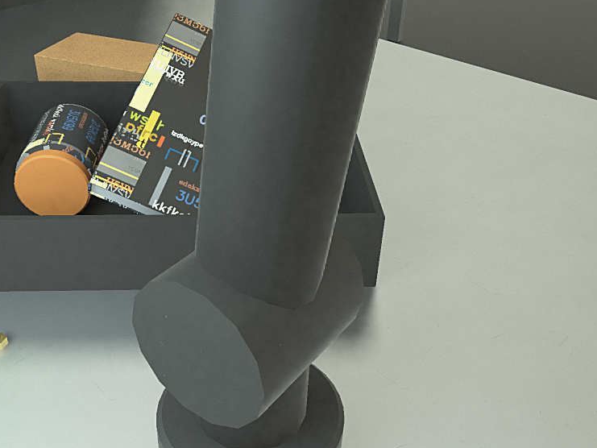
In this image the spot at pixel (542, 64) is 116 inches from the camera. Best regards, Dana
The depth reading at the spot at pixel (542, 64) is 116 inches.
